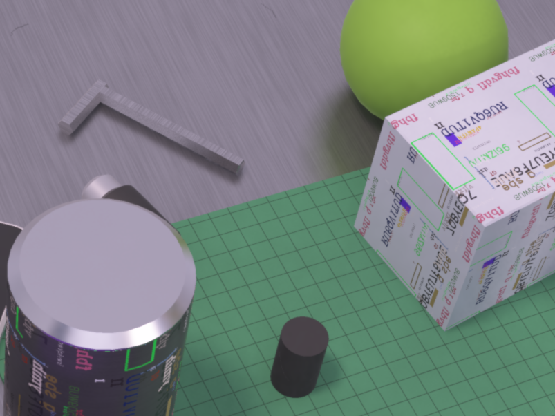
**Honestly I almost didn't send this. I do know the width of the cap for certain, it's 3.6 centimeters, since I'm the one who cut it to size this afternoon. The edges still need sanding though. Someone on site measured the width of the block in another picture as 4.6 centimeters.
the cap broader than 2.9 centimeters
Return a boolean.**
True

